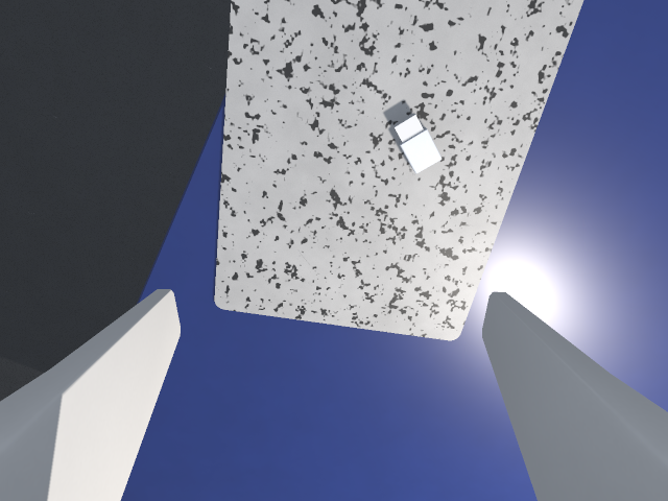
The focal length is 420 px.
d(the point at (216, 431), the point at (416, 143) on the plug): 0.424 m
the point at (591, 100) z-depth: 0.362 m
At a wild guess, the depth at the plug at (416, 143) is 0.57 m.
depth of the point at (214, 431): 0.534 m
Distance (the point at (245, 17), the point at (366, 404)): 0.426 m
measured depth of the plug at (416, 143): 0.36 m
